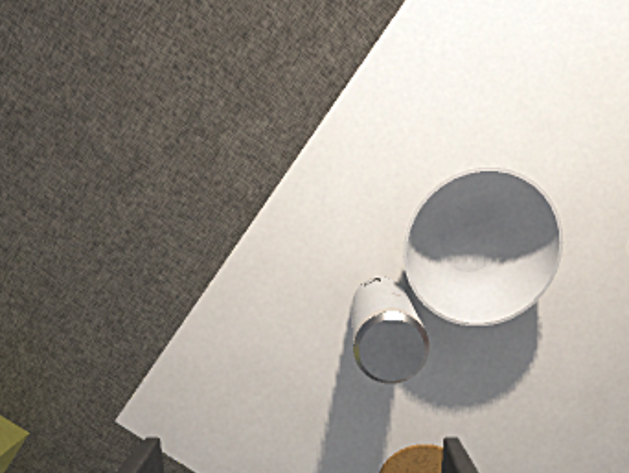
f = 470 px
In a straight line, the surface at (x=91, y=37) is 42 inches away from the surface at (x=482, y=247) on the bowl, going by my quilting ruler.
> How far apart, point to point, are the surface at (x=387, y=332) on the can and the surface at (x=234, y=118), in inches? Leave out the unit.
36.7
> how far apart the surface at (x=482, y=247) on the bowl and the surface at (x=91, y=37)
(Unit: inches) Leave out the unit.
42
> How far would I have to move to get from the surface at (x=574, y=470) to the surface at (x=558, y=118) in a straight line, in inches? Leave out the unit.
13.9
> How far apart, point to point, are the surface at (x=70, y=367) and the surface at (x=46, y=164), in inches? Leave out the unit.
20.2
